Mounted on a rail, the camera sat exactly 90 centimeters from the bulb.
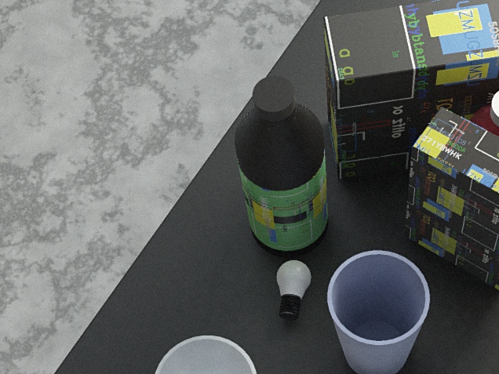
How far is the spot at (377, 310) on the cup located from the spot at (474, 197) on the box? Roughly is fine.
Approx. 13 centimeters
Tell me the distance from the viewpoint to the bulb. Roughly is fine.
90 centimeters
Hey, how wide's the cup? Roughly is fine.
Approx. 7 centimeters
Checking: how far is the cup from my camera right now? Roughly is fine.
Approx. 89 centimeters
